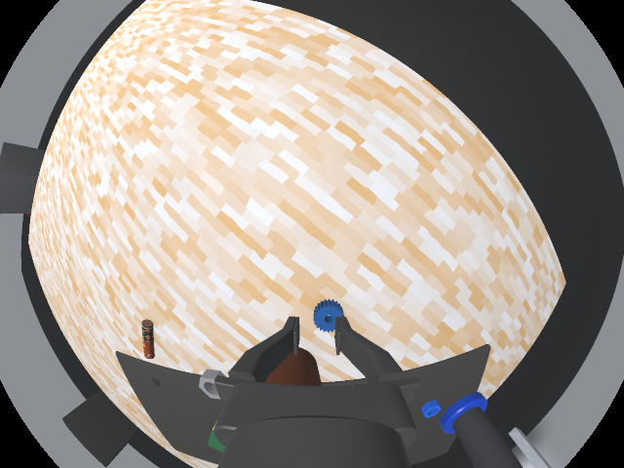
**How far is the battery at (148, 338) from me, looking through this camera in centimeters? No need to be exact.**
22

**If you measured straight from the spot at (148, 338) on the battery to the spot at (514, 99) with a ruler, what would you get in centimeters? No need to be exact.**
208

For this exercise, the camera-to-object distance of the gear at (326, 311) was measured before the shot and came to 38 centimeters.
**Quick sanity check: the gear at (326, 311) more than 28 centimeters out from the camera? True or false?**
true

